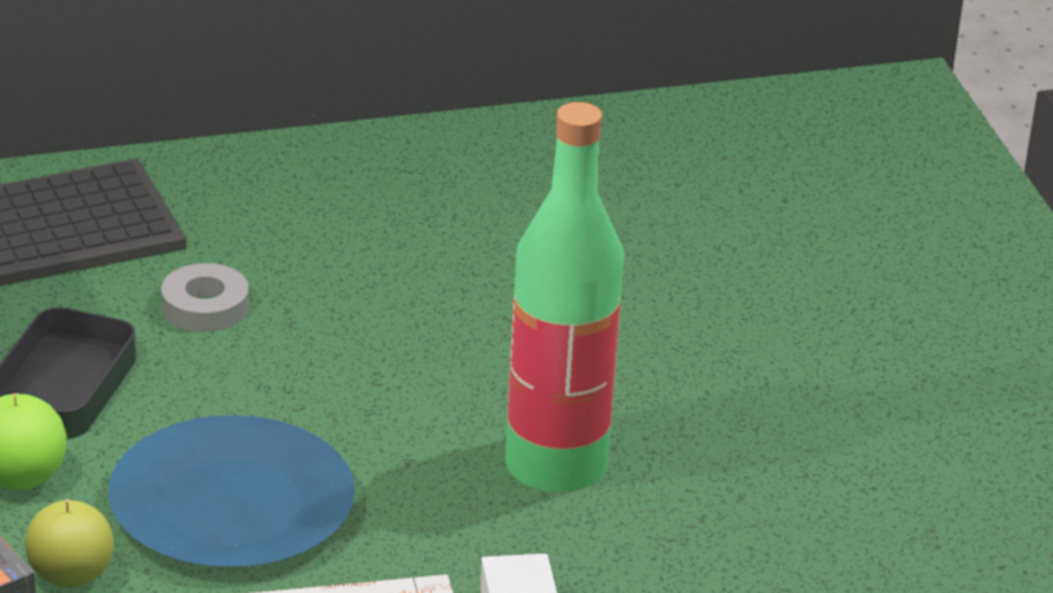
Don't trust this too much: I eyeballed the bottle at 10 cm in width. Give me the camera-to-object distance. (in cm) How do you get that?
True size: about 7.4 cm
Endpoints: (515, 294), (620, 300)
Apparent size = sqrt((620 - 515)^2 + (300 - 294)^2) = 105 px
Focal length: about 3260 px
Distance from the camera = focal length * true size / apparent size = 3260 * 7.4 / 105 = 229.8 cm
